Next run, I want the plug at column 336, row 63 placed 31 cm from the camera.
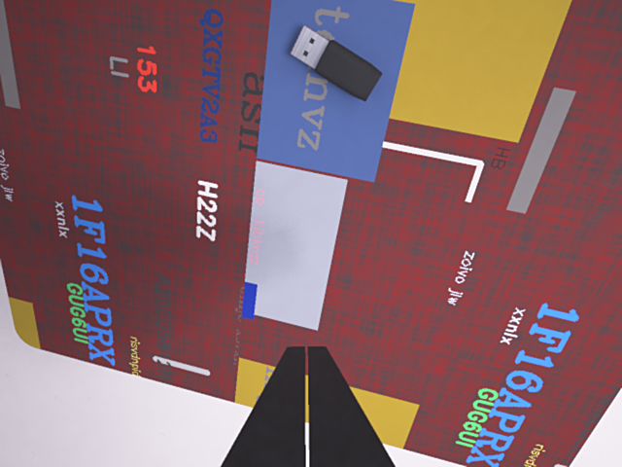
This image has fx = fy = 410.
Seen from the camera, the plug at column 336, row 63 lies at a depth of 17 cm.
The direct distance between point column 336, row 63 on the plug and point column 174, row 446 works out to 28 cm.
